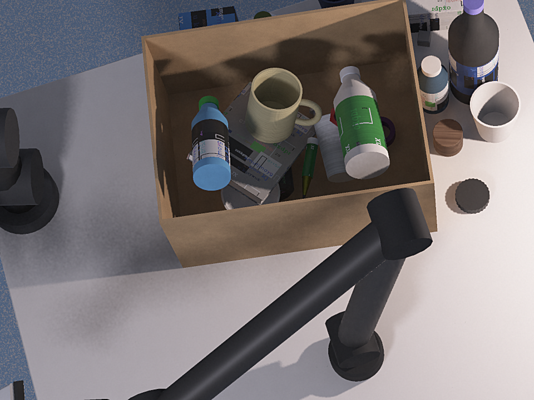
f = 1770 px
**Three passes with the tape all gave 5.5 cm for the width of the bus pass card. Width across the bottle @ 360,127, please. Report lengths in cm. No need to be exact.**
Probably around 6 cm.

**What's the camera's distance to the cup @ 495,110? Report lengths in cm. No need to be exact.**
Around 278 cm.

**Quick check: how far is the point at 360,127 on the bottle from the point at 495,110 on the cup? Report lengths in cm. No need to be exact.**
Roughly 31 cm.

